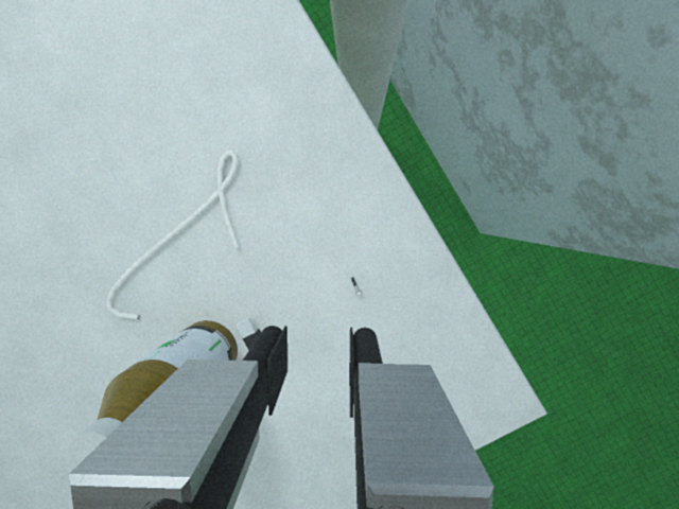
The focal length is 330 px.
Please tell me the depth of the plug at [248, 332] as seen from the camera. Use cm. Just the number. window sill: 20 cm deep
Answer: 31.7
